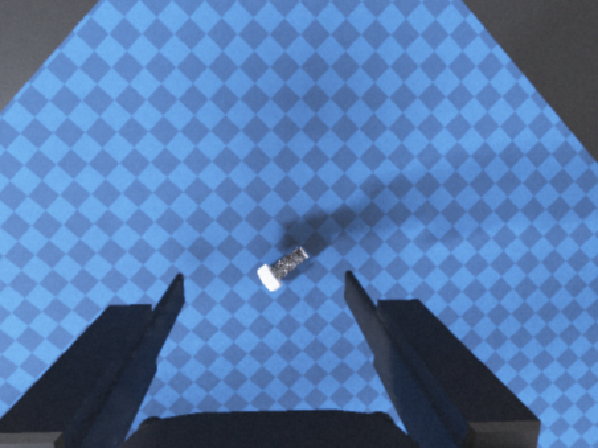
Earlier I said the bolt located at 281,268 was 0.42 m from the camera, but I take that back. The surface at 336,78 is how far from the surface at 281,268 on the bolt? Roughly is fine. About 0.1 m
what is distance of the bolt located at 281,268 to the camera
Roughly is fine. About 0.15 m
